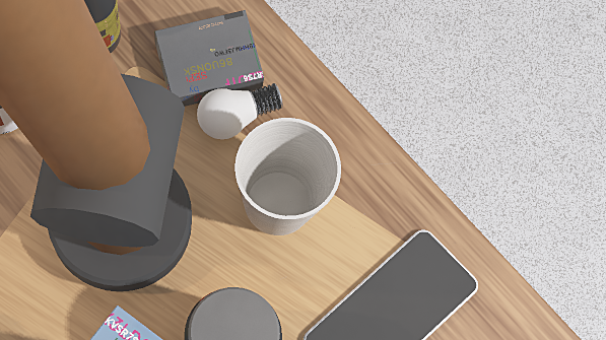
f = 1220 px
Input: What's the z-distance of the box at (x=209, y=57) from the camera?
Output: 112.2 cm
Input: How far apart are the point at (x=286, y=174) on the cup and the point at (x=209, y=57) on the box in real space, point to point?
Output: 12.9 cm
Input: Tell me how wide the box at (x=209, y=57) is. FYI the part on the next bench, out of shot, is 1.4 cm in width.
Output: 8.8 cm
